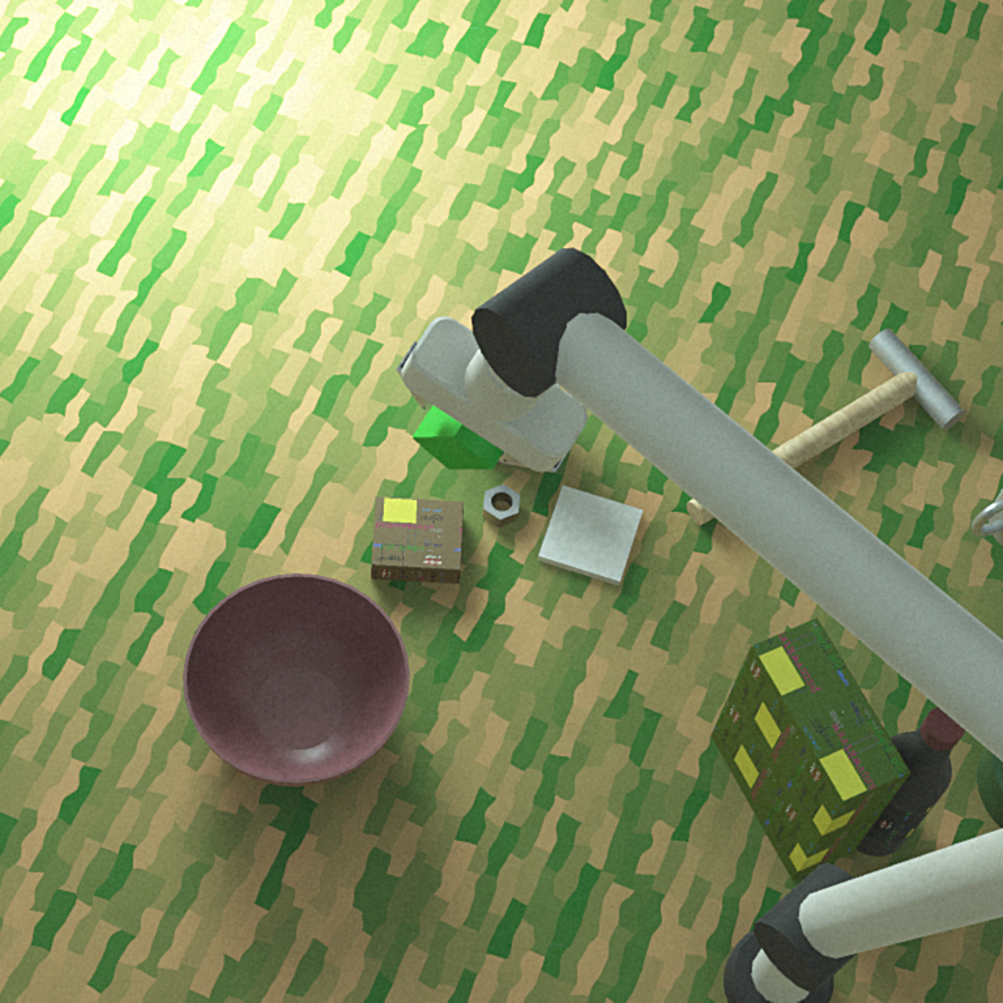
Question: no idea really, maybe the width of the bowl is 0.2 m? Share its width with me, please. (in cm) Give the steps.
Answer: Depth ~ 171.1 cm
Opposite edges: (218, 756), (373, 601)
Apparent size = sqrt((373 - 218)**2 + (756 - 601)**2) = 219 px
Focal length ~ 2000 px
True size = depth * apparent size / focal length = 171.1 * 219 / 2000 = 18.7 cm
